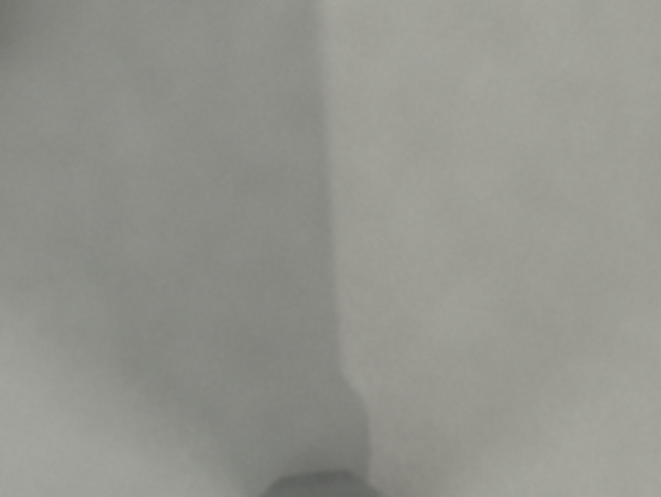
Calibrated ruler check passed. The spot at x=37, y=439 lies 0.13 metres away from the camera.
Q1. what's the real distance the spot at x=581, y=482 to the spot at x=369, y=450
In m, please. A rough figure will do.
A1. 0.02 metres

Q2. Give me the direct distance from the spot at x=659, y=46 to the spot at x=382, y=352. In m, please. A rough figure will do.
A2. 0.04 metres

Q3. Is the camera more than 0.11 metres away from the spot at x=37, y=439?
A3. Yes

